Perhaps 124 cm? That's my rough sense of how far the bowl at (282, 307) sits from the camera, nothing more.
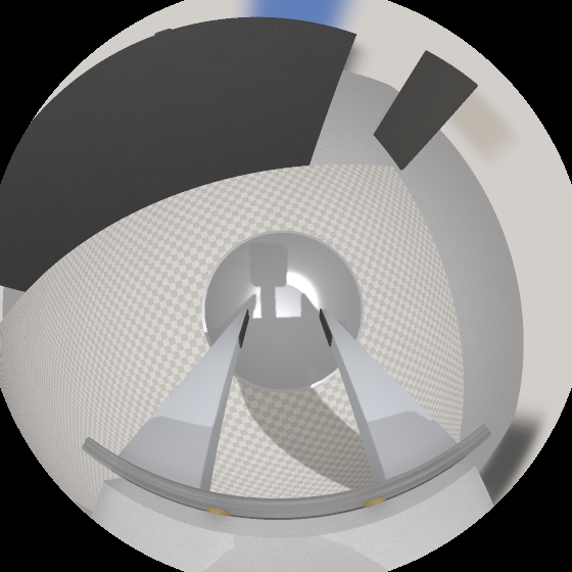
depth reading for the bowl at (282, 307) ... 20 cm.
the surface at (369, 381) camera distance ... 6 cm.
